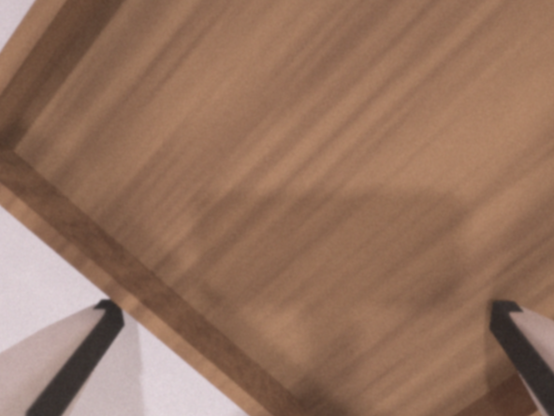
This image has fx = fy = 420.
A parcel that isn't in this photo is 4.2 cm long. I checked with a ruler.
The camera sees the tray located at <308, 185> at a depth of 10.9 cm.
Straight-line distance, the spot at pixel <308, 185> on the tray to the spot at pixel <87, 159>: 5.8 cm.
